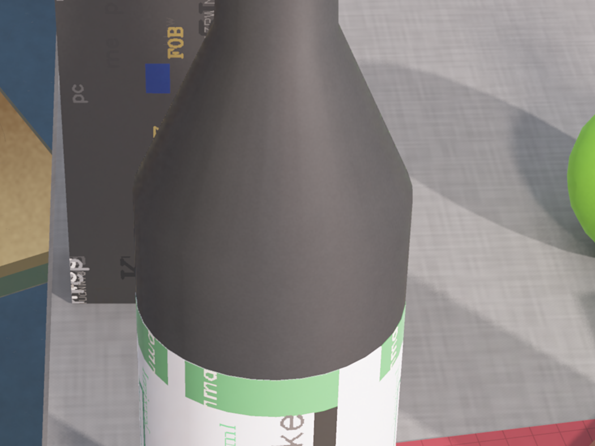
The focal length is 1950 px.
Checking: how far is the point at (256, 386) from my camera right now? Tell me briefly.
52 centimeters, roughly.
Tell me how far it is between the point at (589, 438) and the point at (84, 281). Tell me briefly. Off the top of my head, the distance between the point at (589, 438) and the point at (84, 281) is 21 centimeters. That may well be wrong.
Roughly 20.7 centimeters.
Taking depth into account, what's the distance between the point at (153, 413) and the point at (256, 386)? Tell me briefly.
Somewhere around 4.4 centimeters.
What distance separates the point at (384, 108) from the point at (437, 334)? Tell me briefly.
The distance is about 16.4 centimeters.
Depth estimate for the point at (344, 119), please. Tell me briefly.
Its depth is about 49.6 centimeters.
